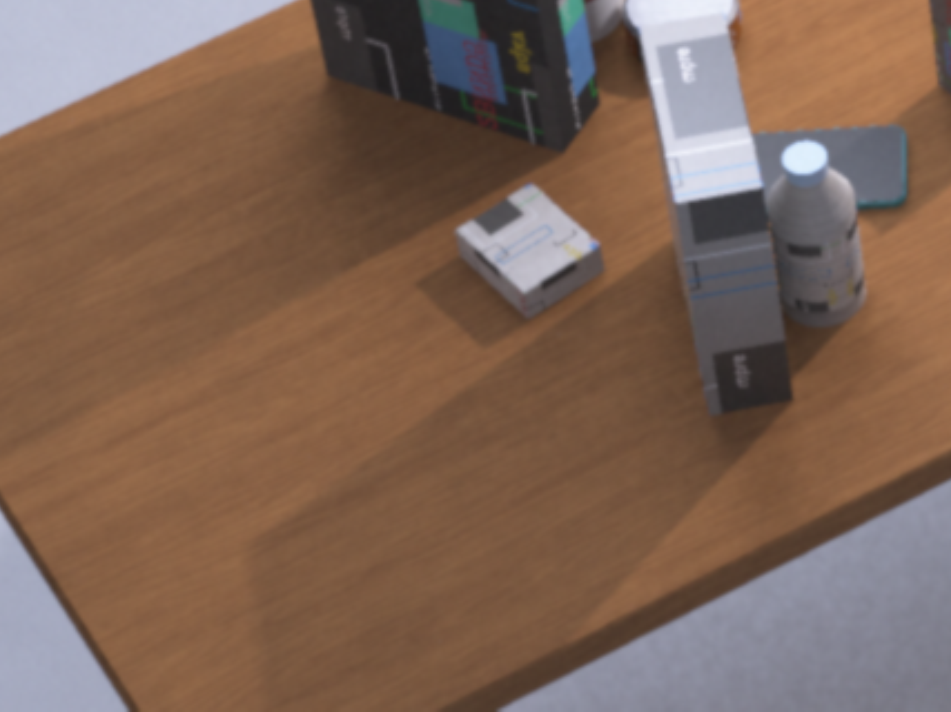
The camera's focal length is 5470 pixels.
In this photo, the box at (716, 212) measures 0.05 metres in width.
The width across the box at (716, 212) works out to 0.05 metres.
